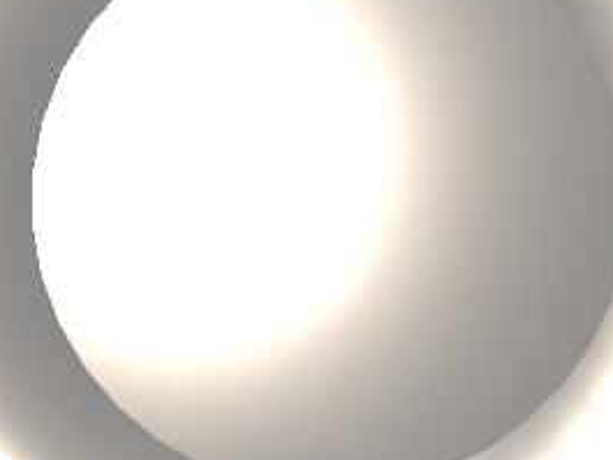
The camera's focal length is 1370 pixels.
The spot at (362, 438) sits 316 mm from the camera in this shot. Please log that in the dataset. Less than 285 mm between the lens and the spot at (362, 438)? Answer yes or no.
No.

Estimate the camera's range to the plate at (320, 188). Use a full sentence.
The camera is separated from the plate at (320, 188) by 304 mm.

